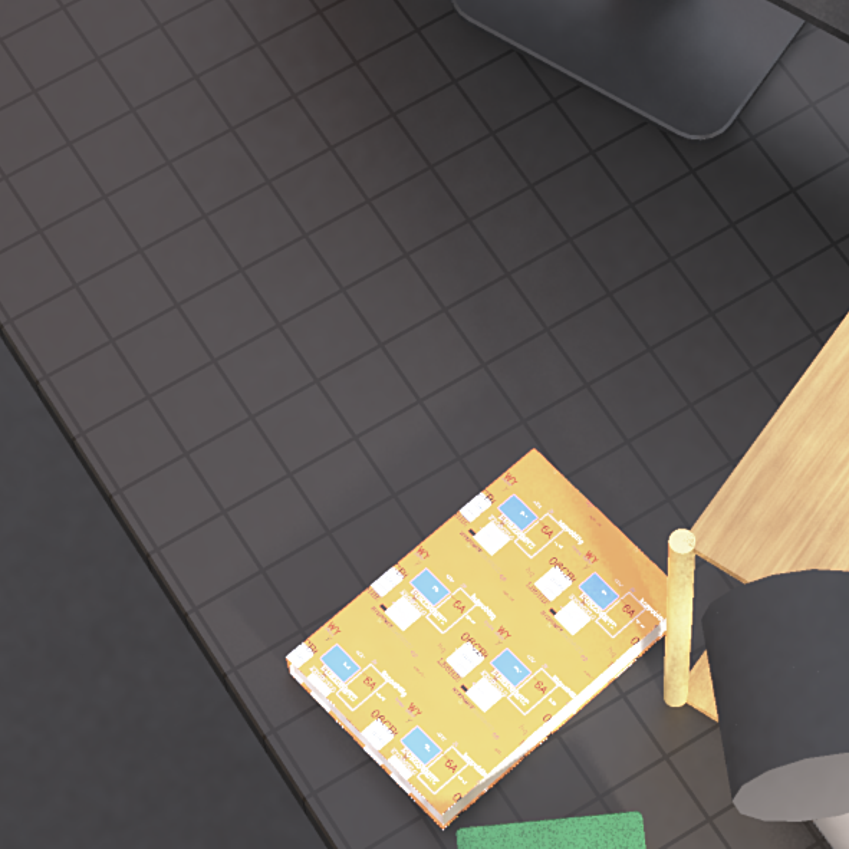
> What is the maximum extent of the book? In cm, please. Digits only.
21
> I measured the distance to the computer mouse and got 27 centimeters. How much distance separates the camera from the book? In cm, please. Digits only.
226
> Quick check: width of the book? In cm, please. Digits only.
15
